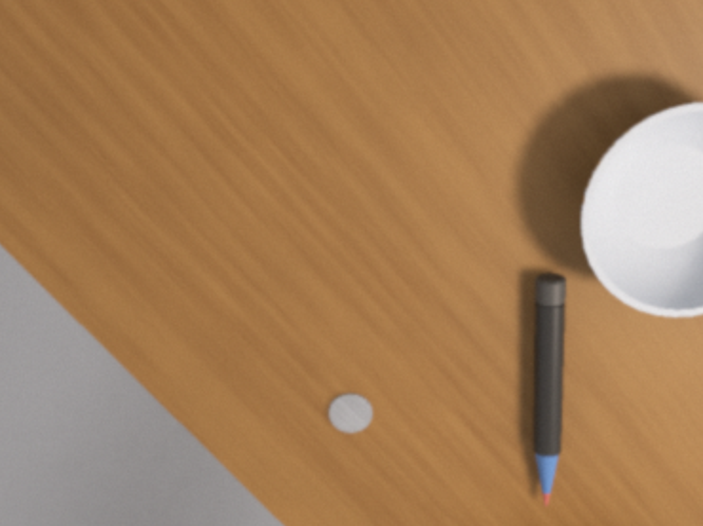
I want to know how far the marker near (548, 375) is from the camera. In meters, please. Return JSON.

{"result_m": 0.387}

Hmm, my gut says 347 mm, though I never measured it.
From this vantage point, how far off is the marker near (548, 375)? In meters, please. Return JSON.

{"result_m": 0.387}

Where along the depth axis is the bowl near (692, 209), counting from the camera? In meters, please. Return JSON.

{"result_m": 0.37}

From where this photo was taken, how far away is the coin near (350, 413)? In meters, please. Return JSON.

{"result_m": 0.407}

